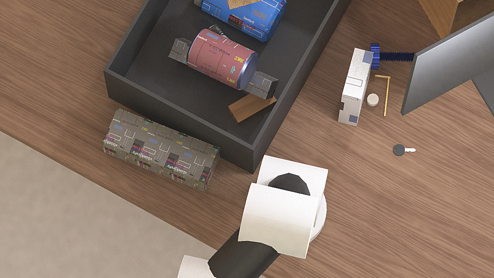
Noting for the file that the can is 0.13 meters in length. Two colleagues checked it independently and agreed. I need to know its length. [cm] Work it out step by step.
Actual span ~ 13.0 cm (your figure)
There's nothing to calculate: the length is 13.0 cm.
